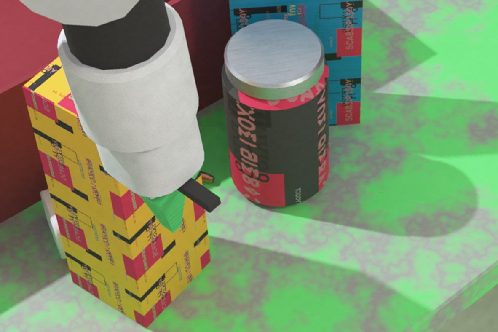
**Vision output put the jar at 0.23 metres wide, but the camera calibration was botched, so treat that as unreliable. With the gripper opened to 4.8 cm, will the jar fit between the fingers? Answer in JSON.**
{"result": false}

